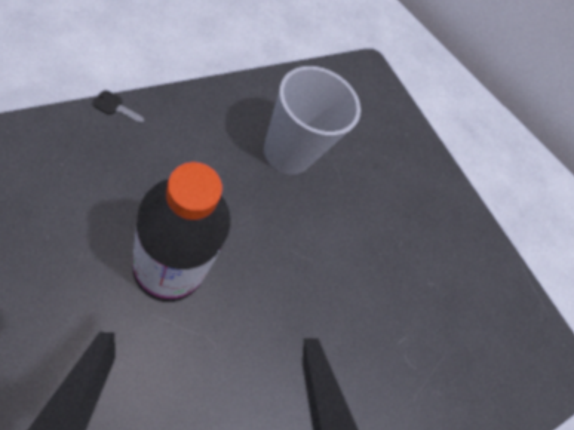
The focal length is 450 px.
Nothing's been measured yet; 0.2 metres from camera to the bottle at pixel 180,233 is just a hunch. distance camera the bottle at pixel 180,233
Around 0.264 metres.
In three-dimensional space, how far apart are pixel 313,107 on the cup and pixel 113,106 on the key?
Around 0.195 metres.
